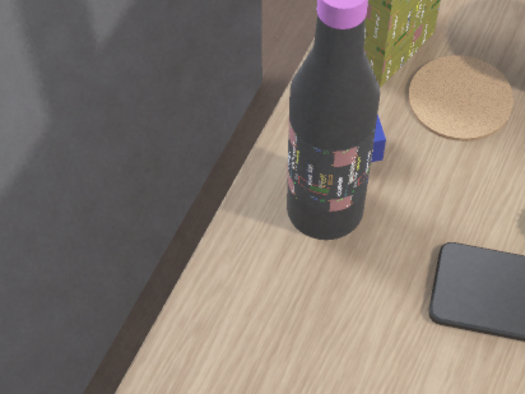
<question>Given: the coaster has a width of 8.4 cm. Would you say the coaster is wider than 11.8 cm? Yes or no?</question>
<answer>no</answer>
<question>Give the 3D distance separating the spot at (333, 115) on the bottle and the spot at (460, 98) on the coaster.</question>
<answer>It comes to 22.4 cm.</answer>
